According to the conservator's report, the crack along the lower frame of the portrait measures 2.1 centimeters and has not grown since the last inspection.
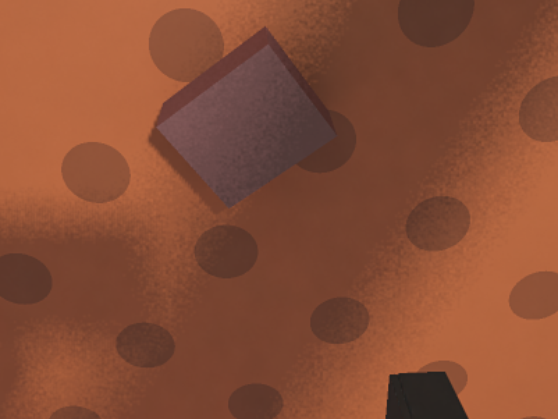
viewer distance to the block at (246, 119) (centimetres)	20
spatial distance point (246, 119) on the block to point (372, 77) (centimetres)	4.7
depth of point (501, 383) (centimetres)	29
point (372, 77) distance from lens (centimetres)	21.8
